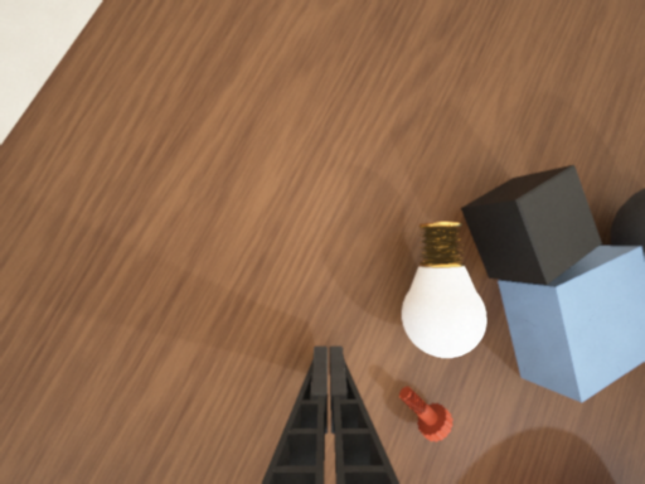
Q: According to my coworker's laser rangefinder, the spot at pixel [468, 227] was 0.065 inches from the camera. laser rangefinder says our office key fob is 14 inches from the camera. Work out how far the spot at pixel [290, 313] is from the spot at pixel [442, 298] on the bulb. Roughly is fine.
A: 2 inches
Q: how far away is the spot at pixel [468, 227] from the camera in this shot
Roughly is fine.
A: That 0.065 inches doesn't fit this picture. I'd estimate 6 inches.
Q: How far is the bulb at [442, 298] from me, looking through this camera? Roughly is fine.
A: 5 inches
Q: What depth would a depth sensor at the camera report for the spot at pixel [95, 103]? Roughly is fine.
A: 4 inches
